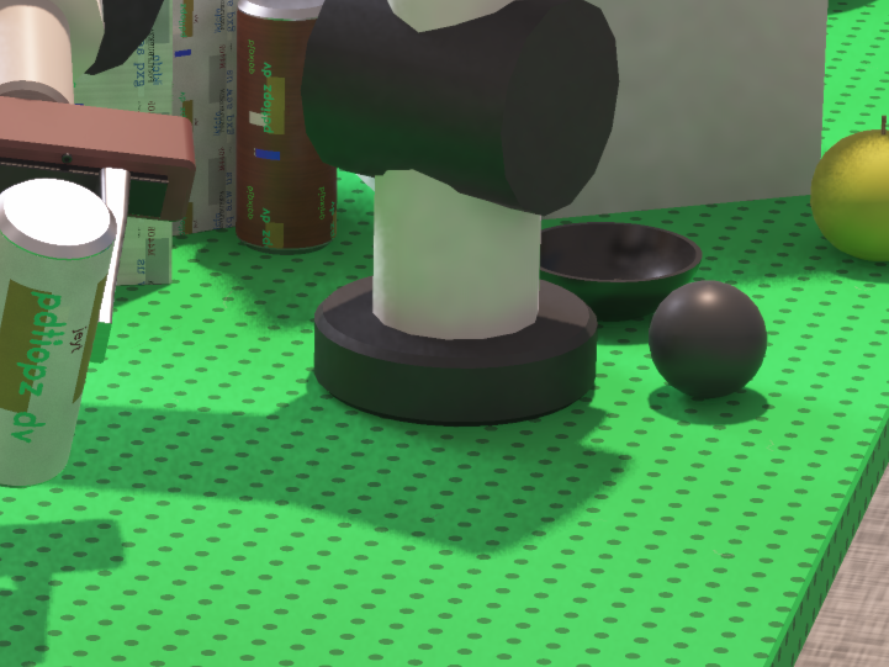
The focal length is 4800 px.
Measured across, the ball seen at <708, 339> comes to 0.06 metres.
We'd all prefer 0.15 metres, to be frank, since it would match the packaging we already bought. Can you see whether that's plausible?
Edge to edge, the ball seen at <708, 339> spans 0.06 metres.
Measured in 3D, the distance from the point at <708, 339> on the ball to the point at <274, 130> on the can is 0.31 metres.
